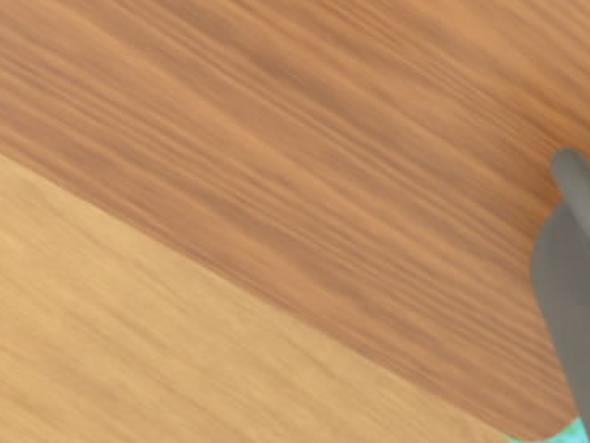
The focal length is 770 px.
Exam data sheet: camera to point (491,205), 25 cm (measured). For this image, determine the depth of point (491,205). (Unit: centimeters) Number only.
25

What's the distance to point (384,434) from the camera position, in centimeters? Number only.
111.4

